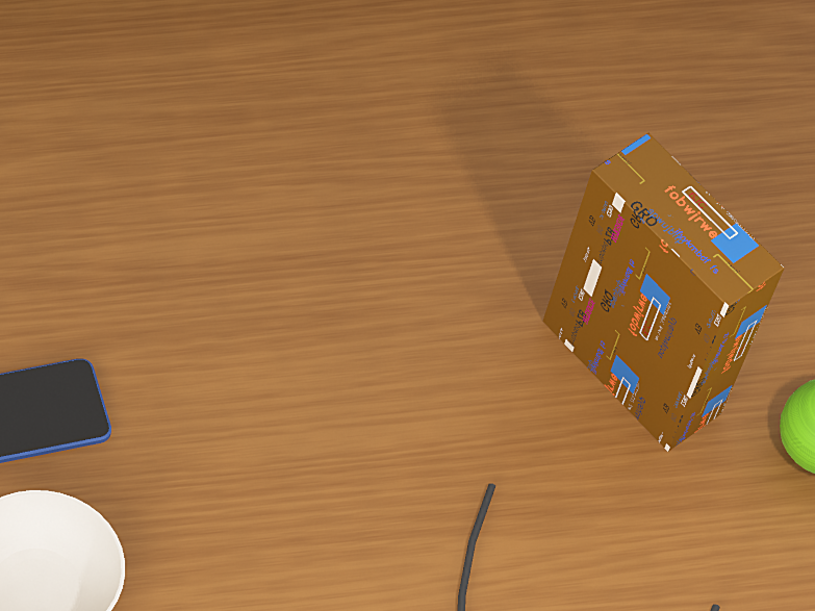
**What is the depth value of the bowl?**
Roughly 2.59 metres from the viewpoint.

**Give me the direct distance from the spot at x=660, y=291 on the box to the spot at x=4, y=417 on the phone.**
Straight line: 0.52 metres.

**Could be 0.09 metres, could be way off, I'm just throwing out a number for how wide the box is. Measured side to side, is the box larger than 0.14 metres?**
yes

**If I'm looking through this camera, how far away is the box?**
The depth is 2.57 metres.

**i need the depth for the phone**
That's 2.65 metres.

